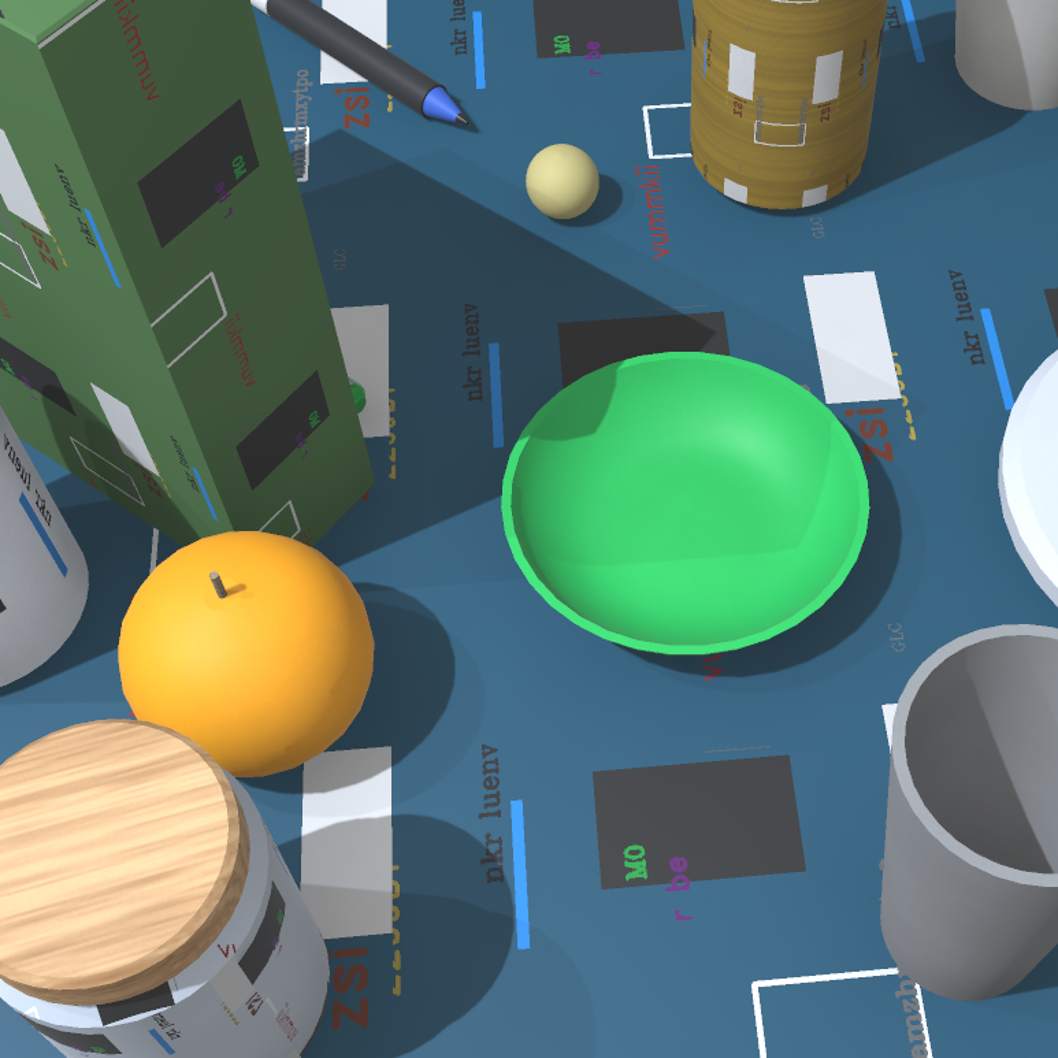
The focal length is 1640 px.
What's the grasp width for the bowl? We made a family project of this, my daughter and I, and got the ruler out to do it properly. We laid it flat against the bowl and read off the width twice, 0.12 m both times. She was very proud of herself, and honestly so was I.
You said it's 0.12 m.
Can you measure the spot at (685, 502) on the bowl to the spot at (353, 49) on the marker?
It comes to 0.255 m.
